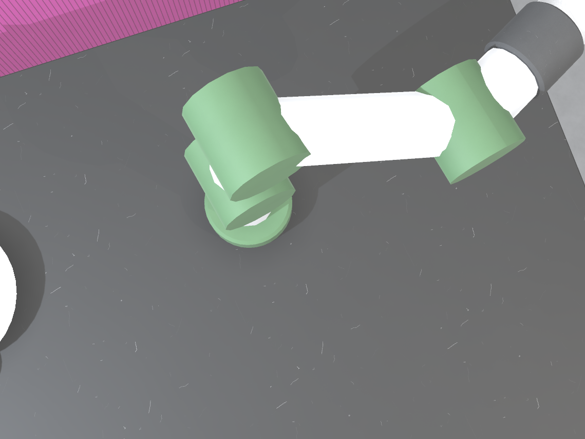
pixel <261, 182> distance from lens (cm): 69.7
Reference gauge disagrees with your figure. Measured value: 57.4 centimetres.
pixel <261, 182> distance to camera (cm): 57.4
